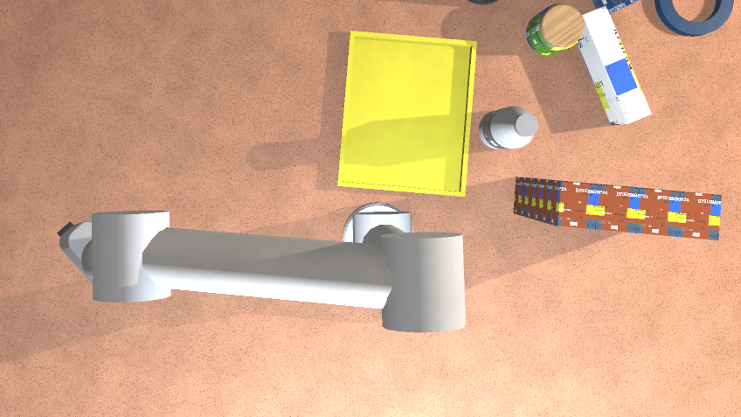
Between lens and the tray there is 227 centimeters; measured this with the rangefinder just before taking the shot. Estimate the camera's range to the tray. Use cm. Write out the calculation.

Distance ≈ 227.0 cm (as stated)
No estimate is needed, so the answer is 227.0 cm.
